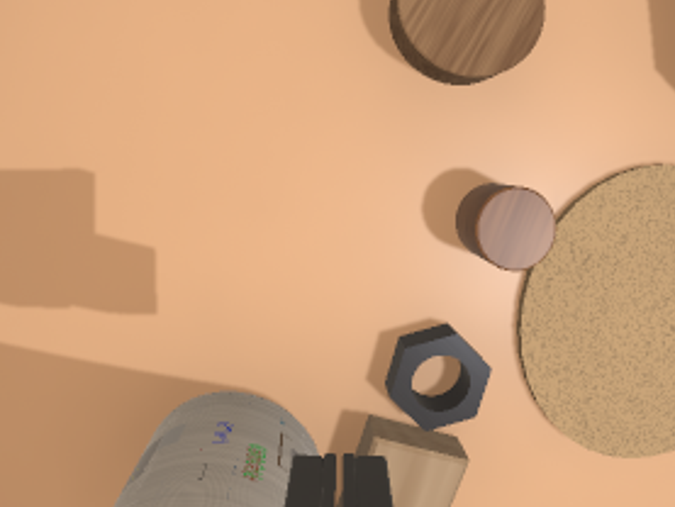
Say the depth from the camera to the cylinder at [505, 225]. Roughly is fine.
approx. 17 centimetres
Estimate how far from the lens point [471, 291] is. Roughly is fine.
approx. 20 centimetres
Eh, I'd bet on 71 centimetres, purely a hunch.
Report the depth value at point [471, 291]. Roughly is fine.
approx. 20 centimetres
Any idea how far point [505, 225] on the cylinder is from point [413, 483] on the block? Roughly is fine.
approx. 8 centimetres
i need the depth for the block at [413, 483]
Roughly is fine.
approx. 18 centimetres
